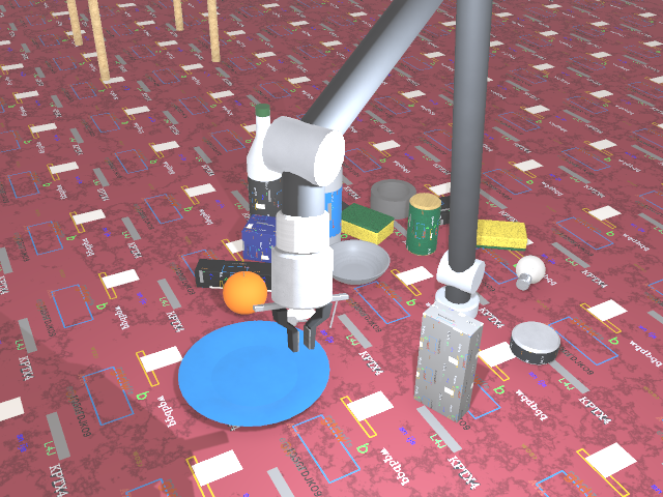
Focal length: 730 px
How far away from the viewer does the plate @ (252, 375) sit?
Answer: Approx. 1259 millimeters
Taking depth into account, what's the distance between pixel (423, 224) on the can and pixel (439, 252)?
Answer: Approx. 96 millimeters
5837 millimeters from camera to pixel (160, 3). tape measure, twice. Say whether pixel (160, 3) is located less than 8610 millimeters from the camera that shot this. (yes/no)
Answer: Yes
